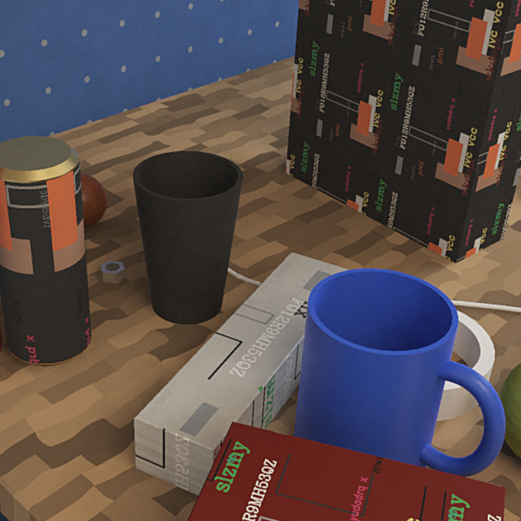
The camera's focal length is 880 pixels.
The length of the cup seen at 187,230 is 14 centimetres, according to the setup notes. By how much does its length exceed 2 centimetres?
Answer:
That comes to 12 centimetres.
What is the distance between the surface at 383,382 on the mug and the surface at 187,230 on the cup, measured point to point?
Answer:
21.5 centimetres
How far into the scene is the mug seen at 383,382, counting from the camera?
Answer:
51.1 centimetres from the camera.
